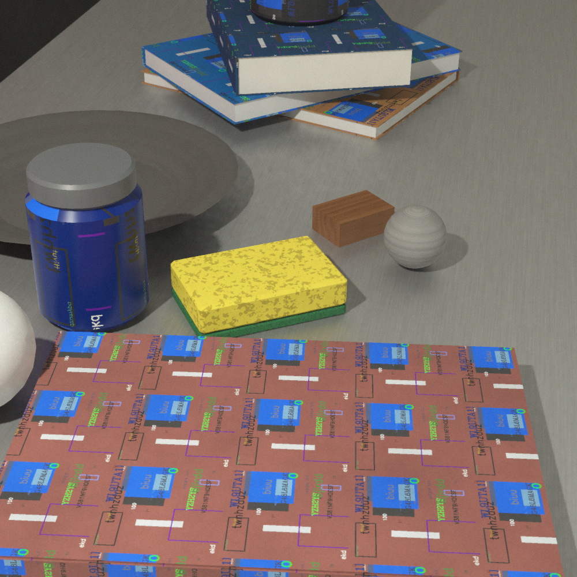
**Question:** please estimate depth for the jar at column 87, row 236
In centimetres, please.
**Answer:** 59 cm

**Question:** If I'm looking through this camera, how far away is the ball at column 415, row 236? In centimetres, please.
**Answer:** 66.9 cm

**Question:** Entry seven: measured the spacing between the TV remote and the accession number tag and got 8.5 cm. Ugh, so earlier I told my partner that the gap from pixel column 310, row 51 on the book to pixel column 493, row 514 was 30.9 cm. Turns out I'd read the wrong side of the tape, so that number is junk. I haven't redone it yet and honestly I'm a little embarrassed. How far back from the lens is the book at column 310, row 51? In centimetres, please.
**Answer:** 86.2 cm

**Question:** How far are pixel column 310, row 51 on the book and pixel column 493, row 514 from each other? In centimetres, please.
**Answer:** 48.7 cm

